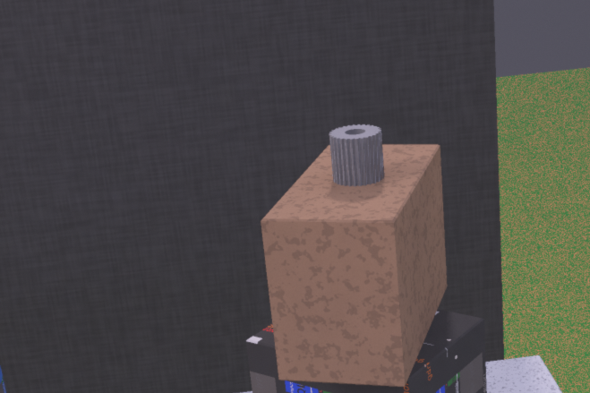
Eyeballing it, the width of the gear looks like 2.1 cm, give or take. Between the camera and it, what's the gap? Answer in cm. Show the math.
True size: about 2.2 cm
Endpoints: (331, 157), (382, 153)
Apparent size = sqrt((382 - 331)^2 + (157 - 153)^2) = 51 px
Focal length: about 1130 px
Distance = focal length * true size / apparent size = 1130 * 2.2 / 51 = 48.7 cm
